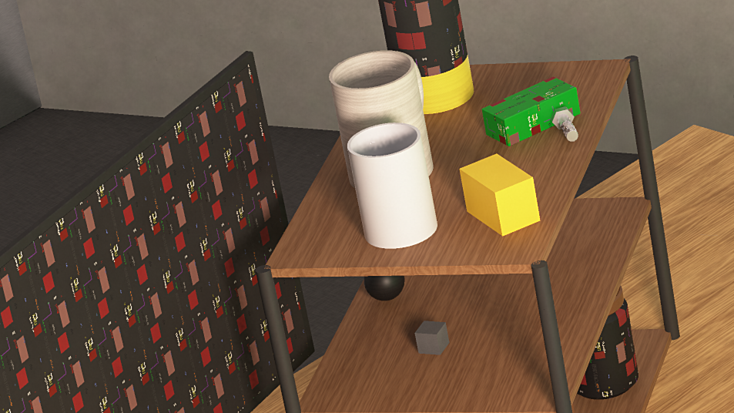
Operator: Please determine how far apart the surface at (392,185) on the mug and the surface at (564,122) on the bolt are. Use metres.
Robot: 0.24 m
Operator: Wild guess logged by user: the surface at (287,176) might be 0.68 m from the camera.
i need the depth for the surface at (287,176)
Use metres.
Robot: 5.84 m
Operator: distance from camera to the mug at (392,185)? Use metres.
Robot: 3.16 m
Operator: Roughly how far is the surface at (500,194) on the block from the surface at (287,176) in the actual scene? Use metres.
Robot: 2.7 m
